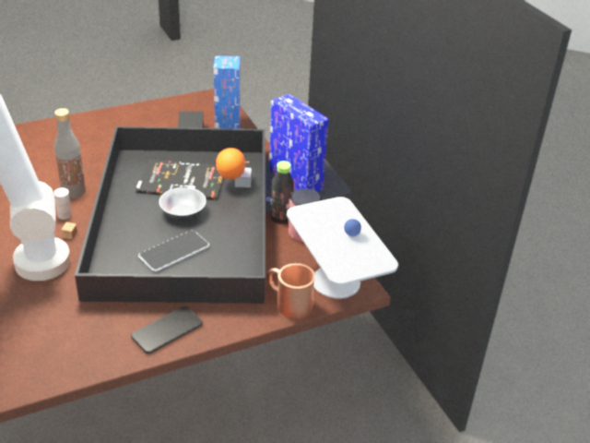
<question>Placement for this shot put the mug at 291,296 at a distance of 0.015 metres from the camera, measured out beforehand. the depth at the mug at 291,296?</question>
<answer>That 0.015 metres doesn't fit this picture. I'd estimate 1.72 metres.</answer>
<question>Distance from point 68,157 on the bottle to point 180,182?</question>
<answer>about 0.29 metres</answer>
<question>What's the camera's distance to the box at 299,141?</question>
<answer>about 2.04 metres</answer>
